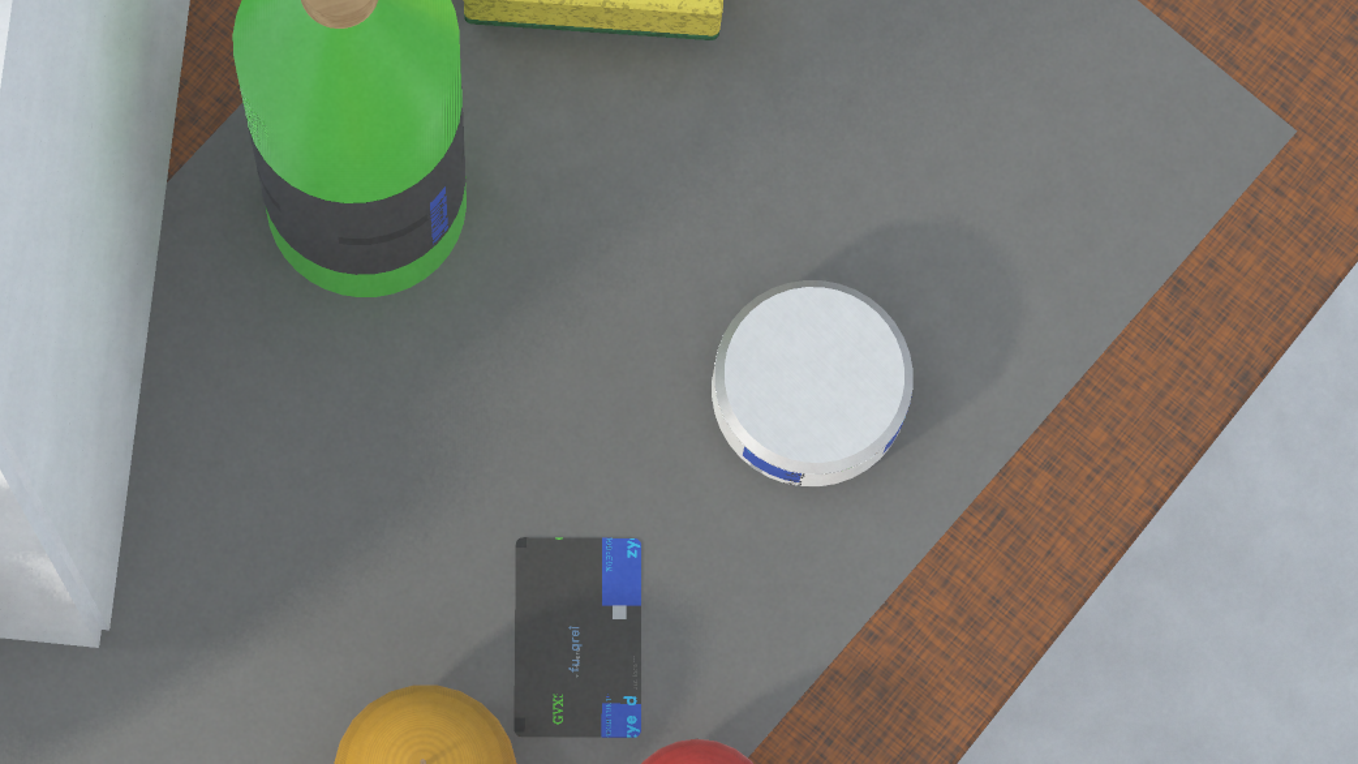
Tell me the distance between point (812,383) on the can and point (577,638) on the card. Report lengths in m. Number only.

0.15

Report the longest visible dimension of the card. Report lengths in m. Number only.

0.09

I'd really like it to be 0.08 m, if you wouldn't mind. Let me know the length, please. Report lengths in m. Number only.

0.09

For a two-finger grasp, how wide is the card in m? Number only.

0.05

